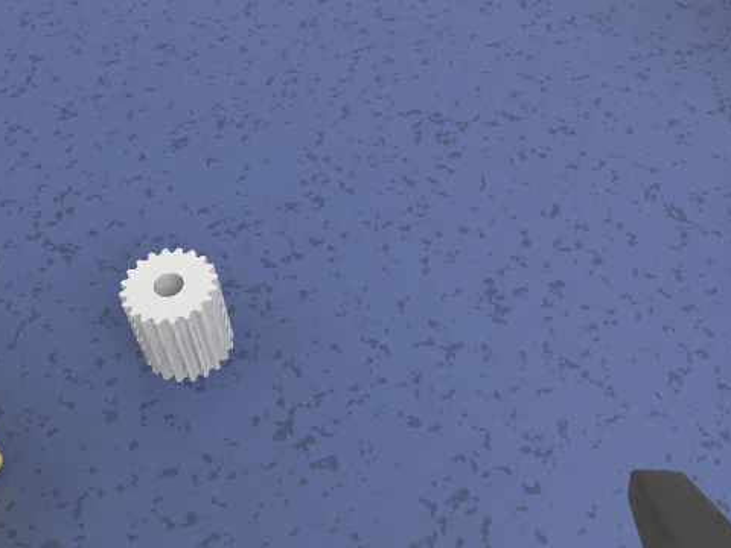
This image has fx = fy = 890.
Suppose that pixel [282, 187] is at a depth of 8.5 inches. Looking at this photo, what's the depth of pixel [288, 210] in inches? Roughly 8.3 inches
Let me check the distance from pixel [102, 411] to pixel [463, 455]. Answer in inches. Roughly 2.8 inches
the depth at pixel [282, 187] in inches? 8.5 inches
